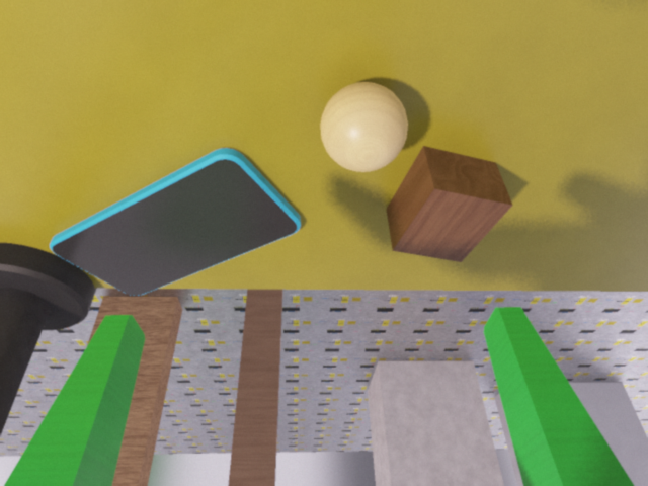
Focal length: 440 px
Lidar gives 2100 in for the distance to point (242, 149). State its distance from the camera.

I think there's been a mix-up: it looks like 9.3 in, not 2100 in.

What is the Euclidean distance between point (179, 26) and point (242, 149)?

About 2.7 in

